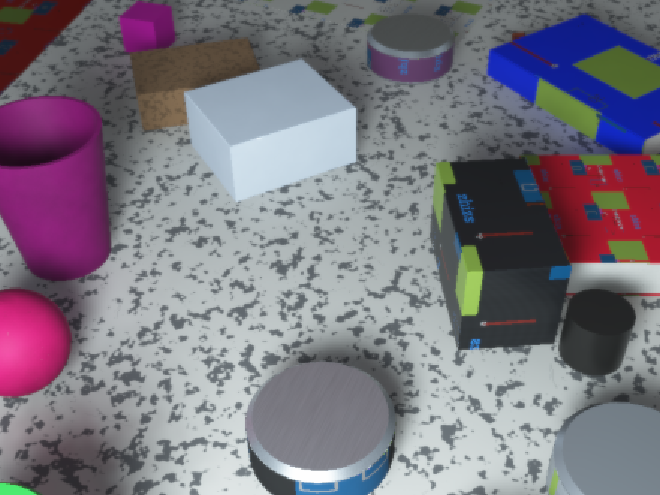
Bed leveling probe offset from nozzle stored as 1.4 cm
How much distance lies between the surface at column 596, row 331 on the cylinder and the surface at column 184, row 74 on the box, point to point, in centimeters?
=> 43.4 cm
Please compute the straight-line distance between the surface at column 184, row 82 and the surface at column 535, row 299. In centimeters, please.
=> 38.2 cm
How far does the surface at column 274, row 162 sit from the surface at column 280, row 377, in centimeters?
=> 23 cm
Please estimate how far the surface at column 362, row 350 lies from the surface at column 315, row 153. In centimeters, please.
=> 19.9 cm
